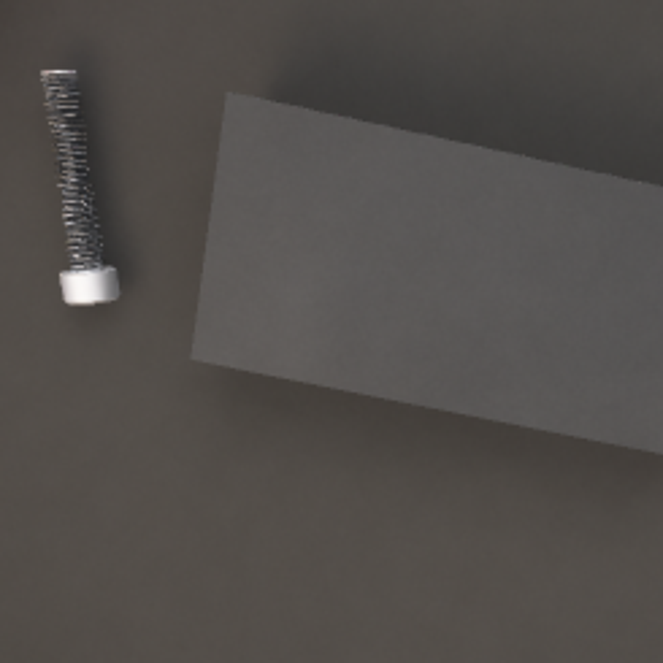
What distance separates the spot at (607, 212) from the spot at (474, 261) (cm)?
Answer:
The straight-line distance between the spot at (607, 212) and the spot at (474, 261) is 2.2 cm.
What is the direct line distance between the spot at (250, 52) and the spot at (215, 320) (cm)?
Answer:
In the real scene, the spot at (250, 52) and the spot at (215, 320) are separated by 4.8 cm, point to point.
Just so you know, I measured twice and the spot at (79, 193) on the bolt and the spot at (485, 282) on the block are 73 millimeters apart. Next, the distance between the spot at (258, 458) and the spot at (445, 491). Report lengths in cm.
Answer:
Between the spot at (258, 458) and the spot at (445, 491), the distance is 3.7 cm.
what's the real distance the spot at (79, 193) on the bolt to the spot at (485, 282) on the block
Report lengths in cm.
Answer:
A string stretched from the spot at (79, 193) on the bolt to the spot at (485, 282) on the block would measure 7.3 cm.
